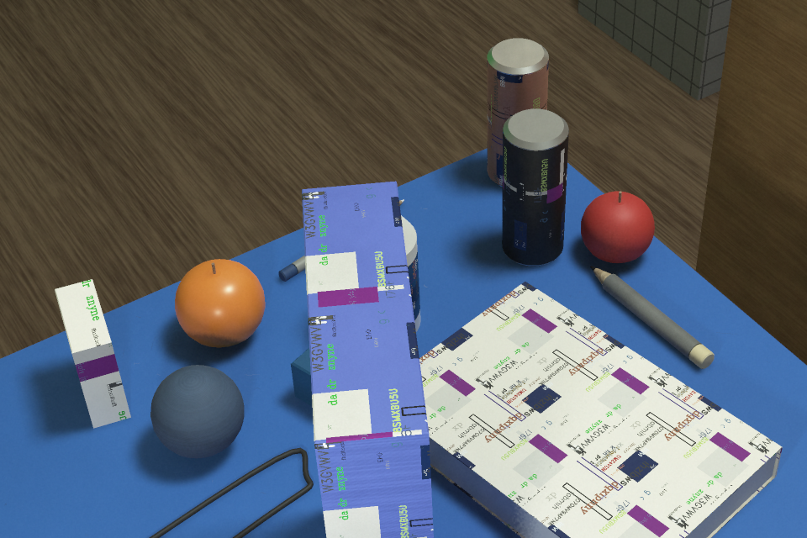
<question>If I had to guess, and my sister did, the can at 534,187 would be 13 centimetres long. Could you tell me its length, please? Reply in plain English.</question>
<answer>13.9 centimetres, roughly.</answer>
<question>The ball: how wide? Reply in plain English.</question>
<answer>It's about 6.8 centimetres across.</answer>
